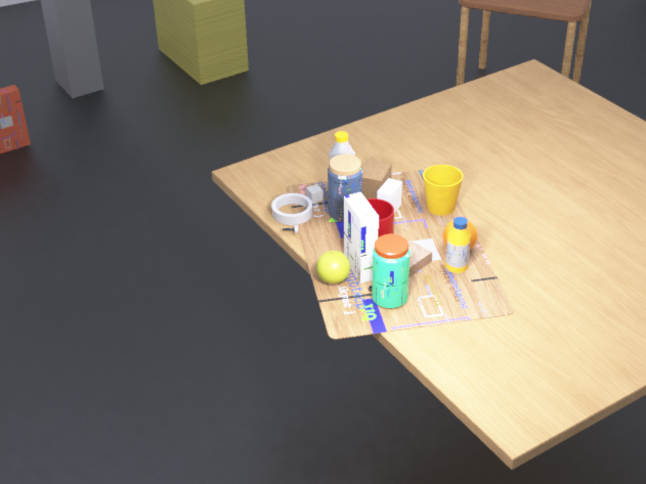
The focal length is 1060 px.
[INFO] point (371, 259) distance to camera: 2.21 metres
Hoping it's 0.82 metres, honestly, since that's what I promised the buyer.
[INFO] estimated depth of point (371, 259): 2.21 metres
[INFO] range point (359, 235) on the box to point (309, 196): 0.34 metres
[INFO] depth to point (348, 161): 2.36 metres
